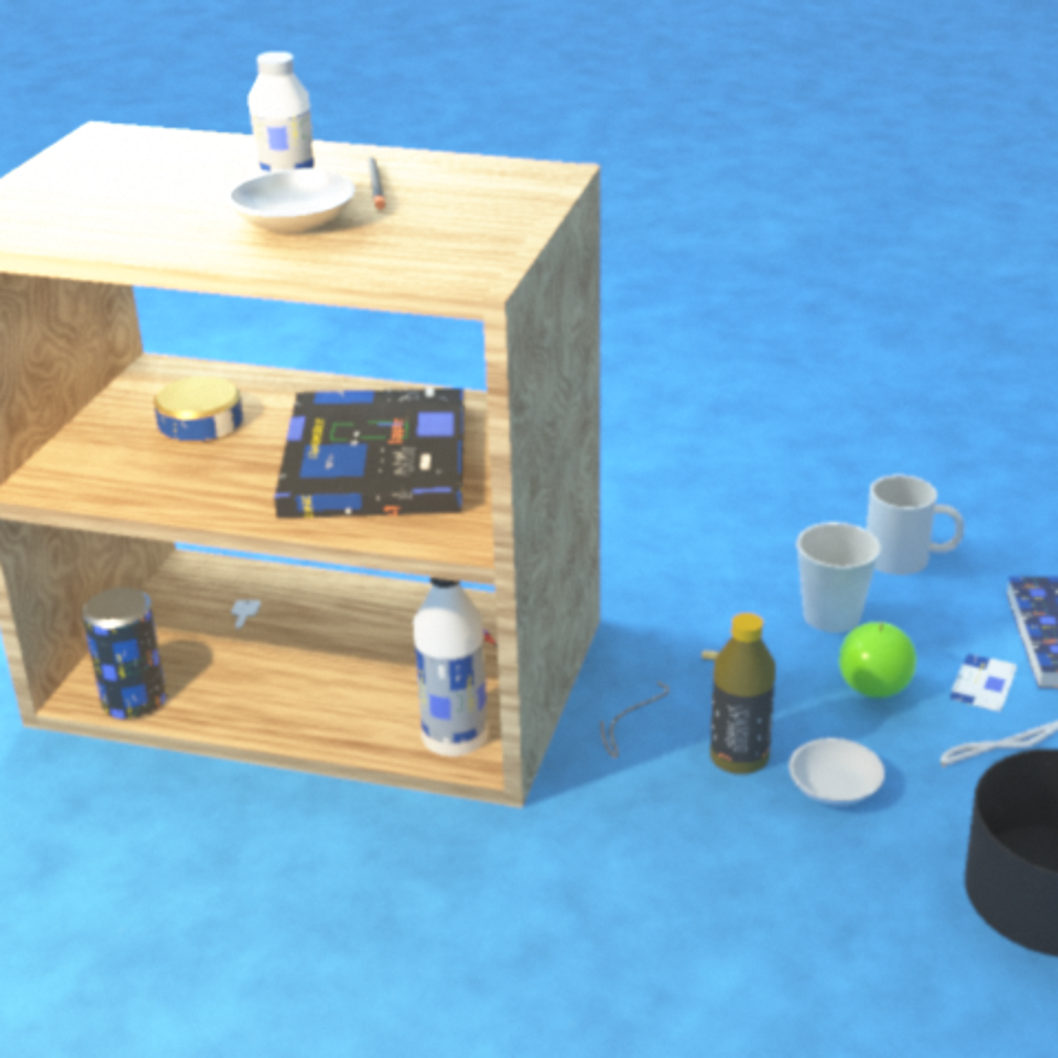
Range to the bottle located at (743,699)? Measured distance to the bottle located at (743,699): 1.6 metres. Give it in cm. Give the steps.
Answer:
Distance = 160.0 cm, as given
So the depth is 160.0 cm.
